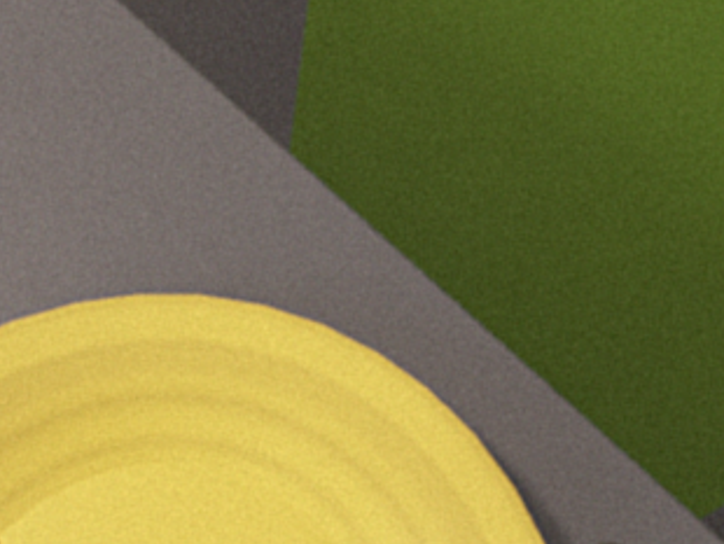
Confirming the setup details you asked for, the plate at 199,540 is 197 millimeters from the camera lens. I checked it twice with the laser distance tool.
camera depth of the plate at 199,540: 197 millimeters
